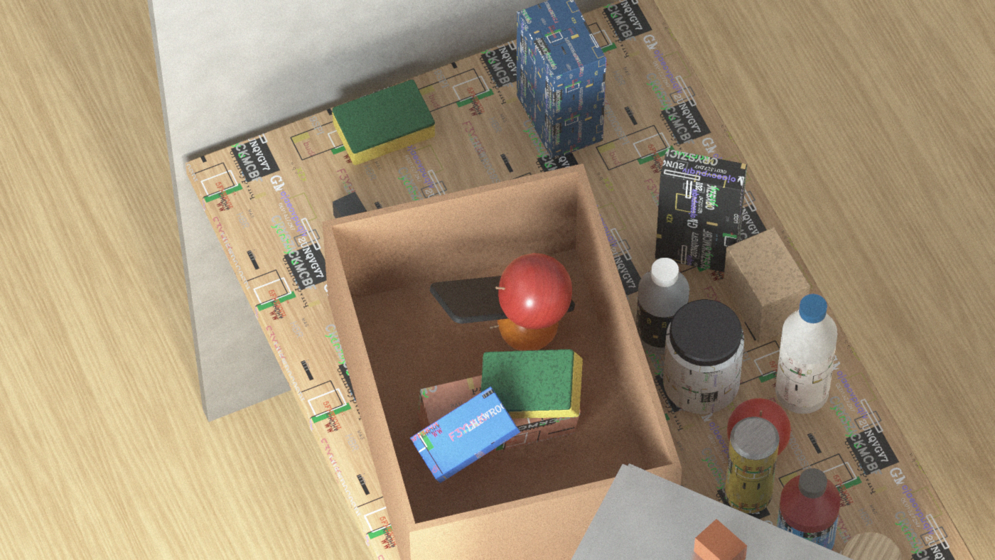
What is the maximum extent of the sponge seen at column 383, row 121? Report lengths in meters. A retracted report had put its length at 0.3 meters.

around 0.11 meters

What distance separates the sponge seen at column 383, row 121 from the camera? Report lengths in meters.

around 4.61 meters

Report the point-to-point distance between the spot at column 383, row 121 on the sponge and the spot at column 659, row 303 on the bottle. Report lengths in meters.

around 0.43 meters

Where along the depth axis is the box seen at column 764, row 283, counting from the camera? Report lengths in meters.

around 4.44 meters

